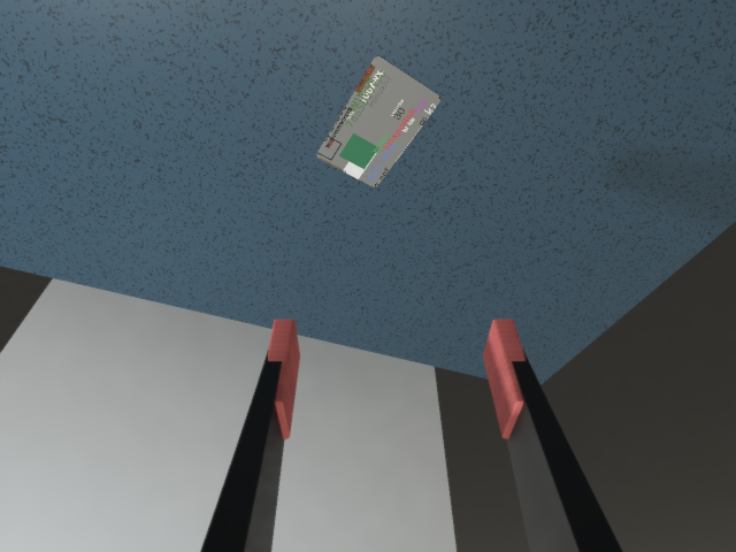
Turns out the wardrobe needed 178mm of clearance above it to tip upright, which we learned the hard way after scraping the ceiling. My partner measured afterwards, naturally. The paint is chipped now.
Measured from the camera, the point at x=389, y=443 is 741mm away.
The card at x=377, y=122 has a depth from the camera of 325mm.
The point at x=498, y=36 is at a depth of 286mm.
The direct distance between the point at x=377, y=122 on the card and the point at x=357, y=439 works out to 543mm.
